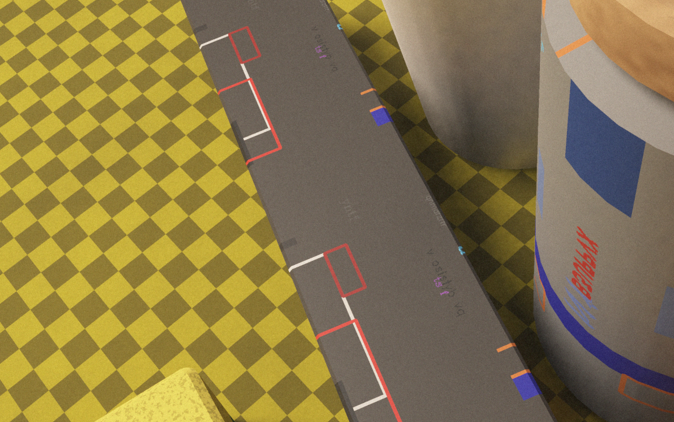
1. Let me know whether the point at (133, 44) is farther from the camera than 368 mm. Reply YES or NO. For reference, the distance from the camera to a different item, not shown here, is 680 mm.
NO.
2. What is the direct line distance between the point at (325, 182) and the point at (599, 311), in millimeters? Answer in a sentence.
It's about 69 mm.
